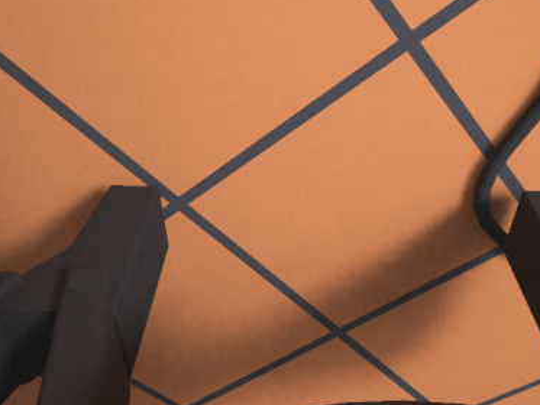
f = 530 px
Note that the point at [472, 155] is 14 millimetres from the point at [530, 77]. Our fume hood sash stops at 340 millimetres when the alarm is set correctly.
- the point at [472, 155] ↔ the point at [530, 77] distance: 14 millimetres.
